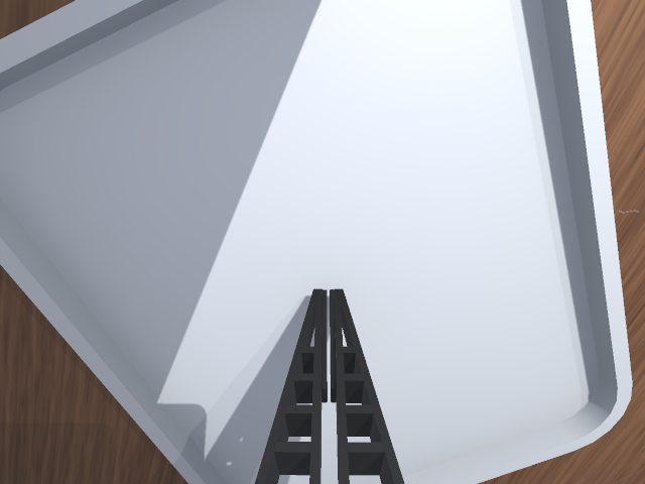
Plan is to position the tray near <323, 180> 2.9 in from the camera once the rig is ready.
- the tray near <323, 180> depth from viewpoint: 4.8 in
